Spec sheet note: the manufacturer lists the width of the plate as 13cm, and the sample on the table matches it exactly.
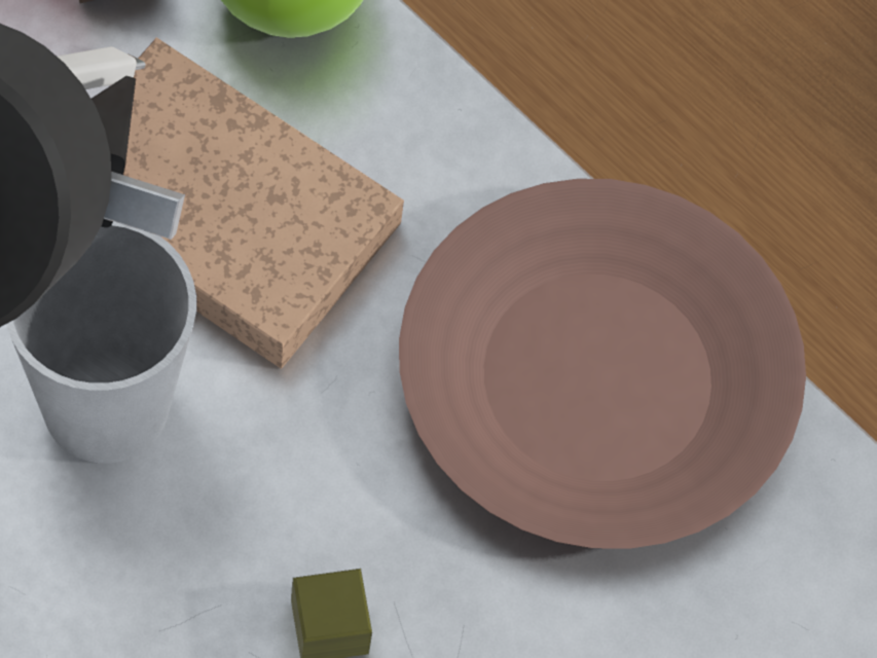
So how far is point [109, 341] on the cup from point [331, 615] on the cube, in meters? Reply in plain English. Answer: A straight line from point [109, 341] on the cup to point [331, 615] on the cube would be 0.12 metres long.
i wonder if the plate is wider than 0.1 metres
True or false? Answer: true
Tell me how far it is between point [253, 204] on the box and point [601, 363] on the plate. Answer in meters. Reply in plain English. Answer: The segment joining point [253, 204] on the box and point [601, 363] on the plate has a length of 0.12 metres.
